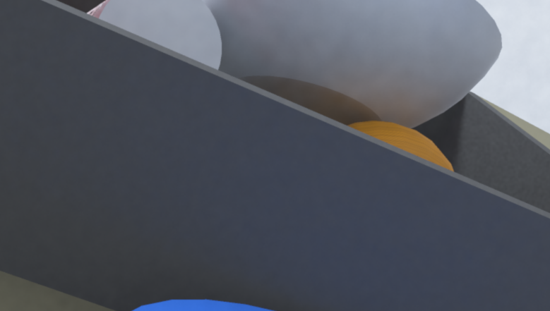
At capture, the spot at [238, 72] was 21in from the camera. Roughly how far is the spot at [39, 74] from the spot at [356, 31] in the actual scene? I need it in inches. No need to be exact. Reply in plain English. Between the spot at [39, 74] and the spot at [356, 31], the distance is 6in.
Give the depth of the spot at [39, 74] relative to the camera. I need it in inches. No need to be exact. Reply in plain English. The depth of the spot at [39, 74] is 15in.
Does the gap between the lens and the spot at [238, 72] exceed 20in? yes
